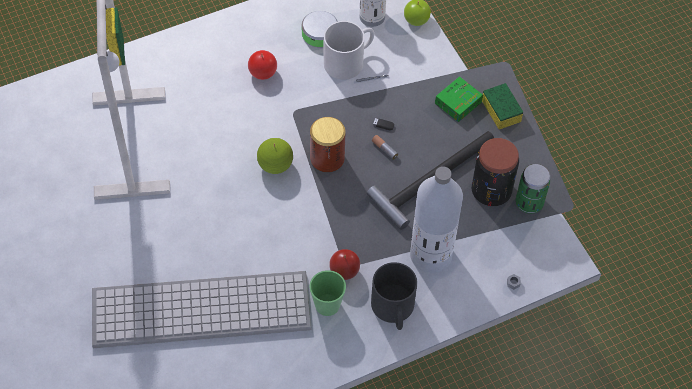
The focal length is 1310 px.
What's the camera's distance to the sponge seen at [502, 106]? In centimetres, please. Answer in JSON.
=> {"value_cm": 288}
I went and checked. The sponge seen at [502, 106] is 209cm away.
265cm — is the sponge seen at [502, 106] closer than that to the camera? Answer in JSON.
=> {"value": true}
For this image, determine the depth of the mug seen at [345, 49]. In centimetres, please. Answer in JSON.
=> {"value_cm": 218}
